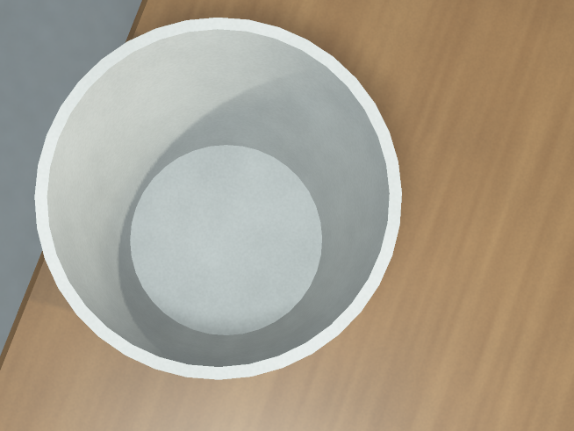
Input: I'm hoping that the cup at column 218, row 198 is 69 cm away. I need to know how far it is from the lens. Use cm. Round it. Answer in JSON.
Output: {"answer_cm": 44}
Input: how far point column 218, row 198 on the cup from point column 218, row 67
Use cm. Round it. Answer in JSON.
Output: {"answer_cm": 6}
